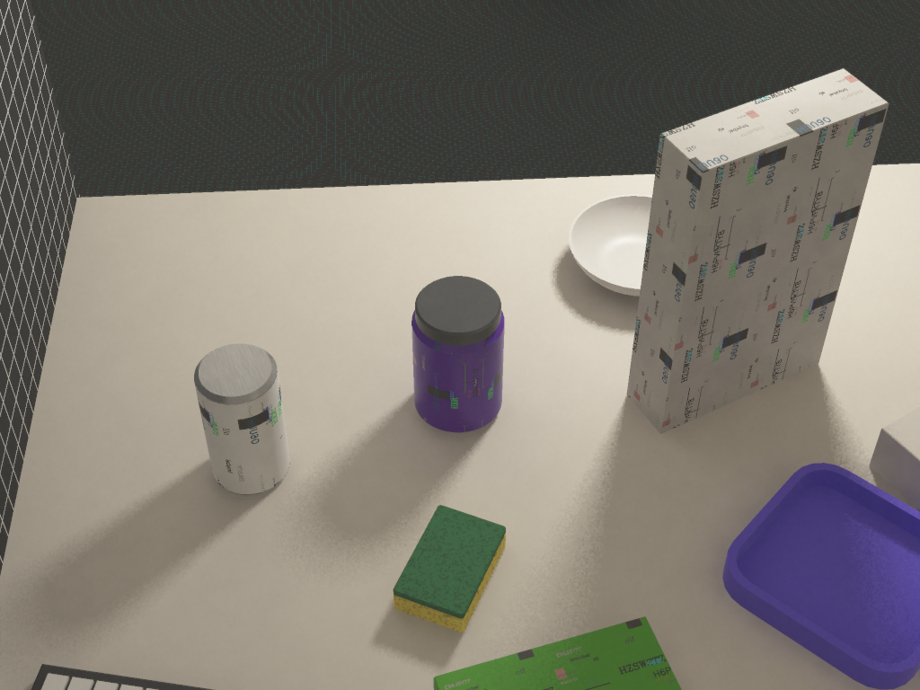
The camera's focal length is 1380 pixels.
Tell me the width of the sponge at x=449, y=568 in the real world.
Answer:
6.3 cm.
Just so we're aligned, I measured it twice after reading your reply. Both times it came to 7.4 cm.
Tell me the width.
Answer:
7.4 cm.
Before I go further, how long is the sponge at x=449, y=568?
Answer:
11.1 cm.
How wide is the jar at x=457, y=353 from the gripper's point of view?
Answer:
8.9 cm.
